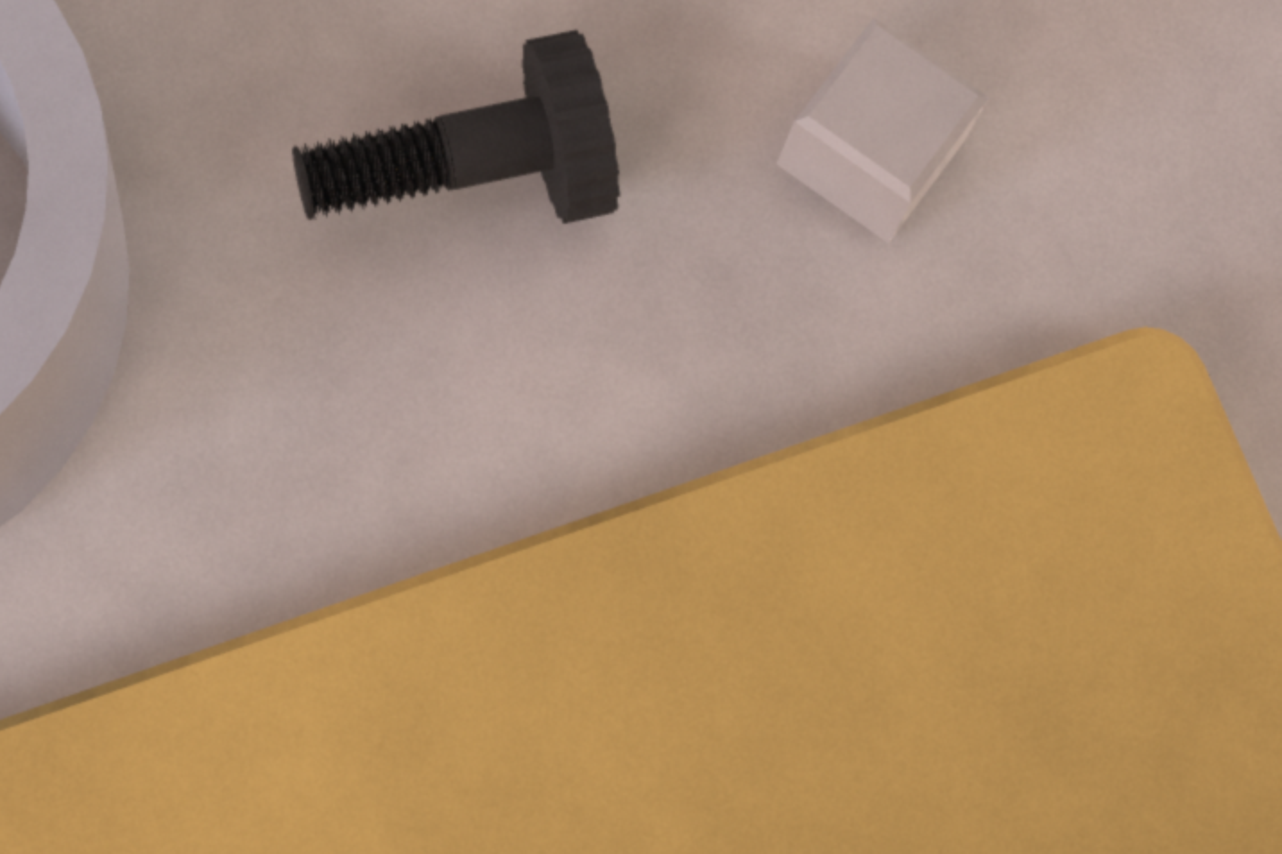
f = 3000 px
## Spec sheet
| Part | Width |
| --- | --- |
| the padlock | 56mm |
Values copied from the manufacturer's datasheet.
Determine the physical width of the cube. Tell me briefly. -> Roughly 22mm.
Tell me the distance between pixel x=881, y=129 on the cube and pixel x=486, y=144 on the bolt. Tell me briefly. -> ~60mm
